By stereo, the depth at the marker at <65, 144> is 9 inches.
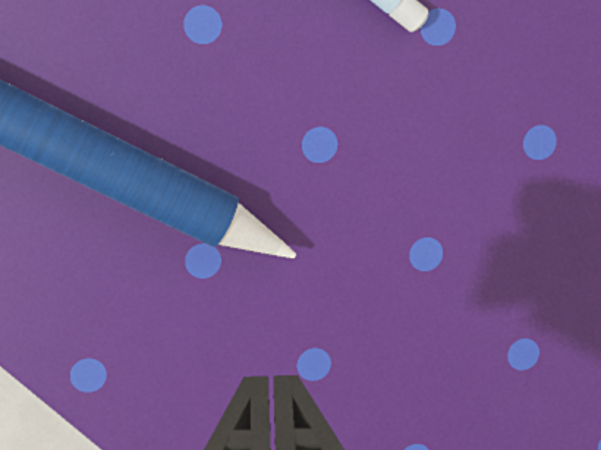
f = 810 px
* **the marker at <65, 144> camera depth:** 9 inches.
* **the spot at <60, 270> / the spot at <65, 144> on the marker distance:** 2 inches.
